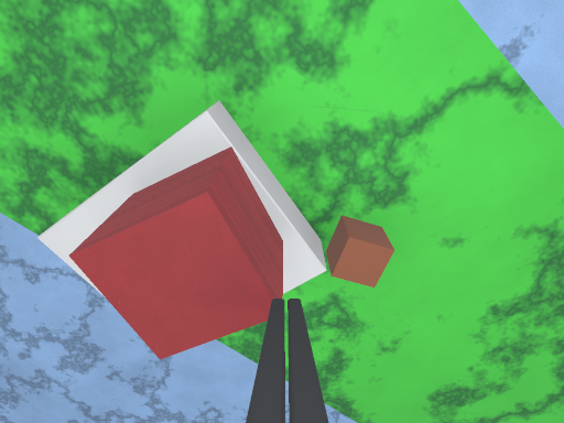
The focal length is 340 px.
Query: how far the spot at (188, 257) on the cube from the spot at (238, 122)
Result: 95mm
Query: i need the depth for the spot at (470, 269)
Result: 227mm
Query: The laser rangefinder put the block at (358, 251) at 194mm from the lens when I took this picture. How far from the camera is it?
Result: 194mm
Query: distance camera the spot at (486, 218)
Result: 216mm
